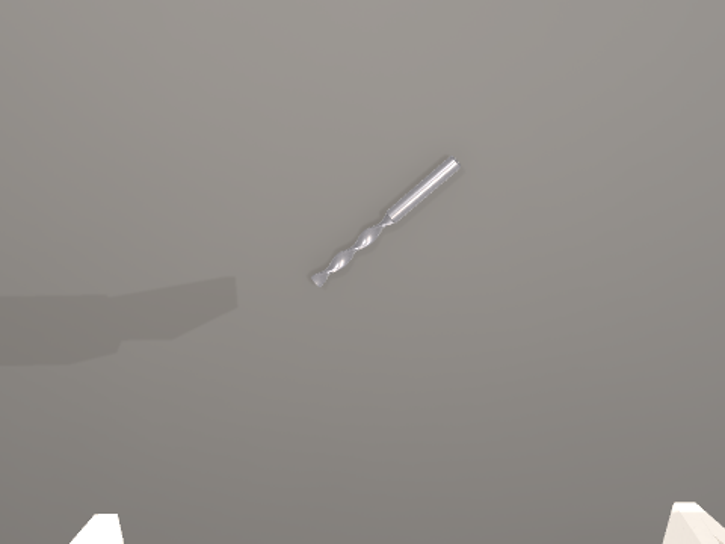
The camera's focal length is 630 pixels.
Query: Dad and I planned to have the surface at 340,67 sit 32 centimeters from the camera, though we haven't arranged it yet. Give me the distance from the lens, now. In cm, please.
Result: 24.6 centimeters
